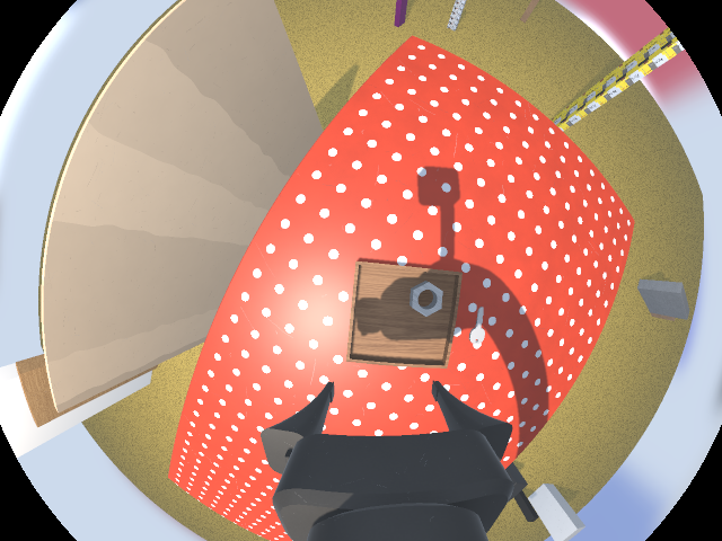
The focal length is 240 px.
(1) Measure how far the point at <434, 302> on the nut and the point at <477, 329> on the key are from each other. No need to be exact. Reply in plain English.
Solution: 0.07 m or so.
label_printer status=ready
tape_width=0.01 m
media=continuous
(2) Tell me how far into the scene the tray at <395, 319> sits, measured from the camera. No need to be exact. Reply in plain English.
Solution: I'd say 0.27 m.
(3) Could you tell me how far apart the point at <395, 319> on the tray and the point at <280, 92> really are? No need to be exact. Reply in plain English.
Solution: 0.64 m or so.
